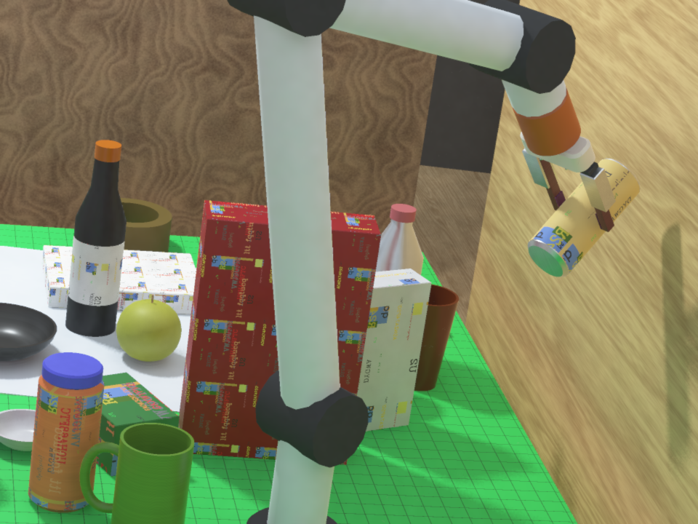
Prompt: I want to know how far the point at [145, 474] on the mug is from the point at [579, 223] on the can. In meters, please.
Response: 0.5 m.

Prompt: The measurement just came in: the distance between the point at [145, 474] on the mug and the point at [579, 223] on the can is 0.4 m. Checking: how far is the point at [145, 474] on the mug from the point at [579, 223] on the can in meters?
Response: 0.4 m.

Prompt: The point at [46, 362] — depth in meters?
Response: 1.5 m.

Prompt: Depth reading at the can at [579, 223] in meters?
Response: 1.6 m.

